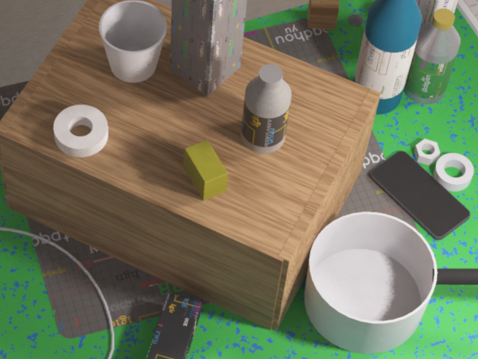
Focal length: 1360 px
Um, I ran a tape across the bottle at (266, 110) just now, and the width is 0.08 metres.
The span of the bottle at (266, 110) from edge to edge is 0.08 metres.
